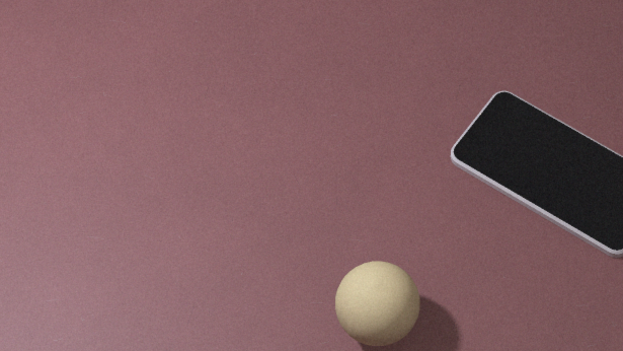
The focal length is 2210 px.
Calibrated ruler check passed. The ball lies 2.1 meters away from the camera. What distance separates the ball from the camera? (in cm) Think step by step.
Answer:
Distance from the camera = 210.0 cm (from the question)
No estimate is needed, so the answer is 210.0 cm.
